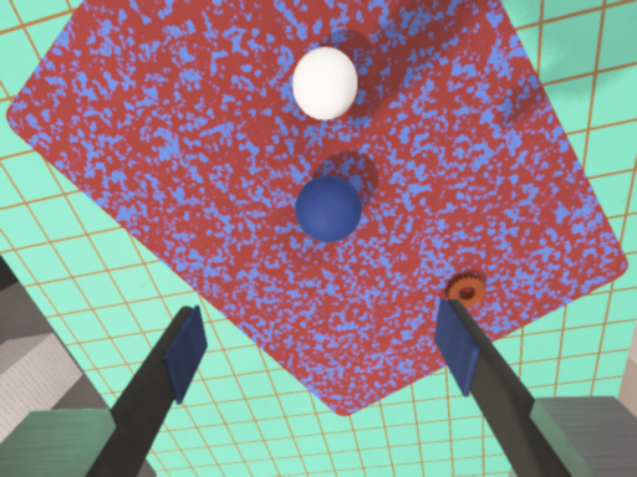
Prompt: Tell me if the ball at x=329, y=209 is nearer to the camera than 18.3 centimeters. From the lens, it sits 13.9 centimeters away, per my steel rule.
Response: yes

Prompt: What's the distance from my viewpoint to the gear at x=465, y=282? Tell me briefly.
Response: 18.5 centimeters.

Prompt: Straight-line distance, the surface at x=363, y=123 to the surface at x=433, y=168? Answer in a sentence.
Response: It comes to 4.5 centimeters.

